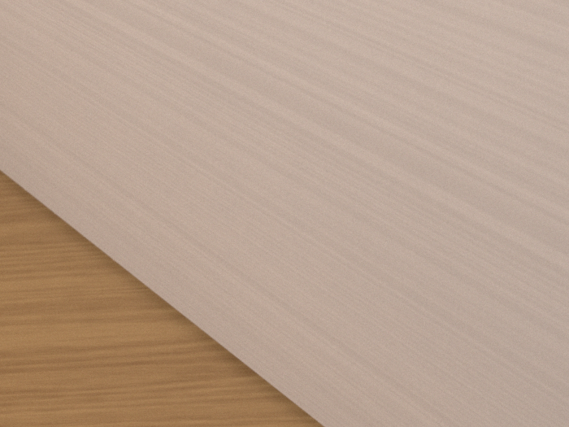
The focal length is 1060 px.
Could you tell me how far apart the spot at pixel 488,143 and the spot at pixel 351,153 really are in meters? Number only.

0.038

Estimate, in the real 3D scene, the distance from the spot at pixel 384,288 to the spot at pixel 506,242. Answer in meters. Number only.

0.041

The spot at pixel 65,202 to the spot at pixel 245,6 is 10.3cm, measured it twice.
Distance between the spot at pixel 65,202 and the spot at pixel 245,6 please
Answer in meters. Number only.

0.103

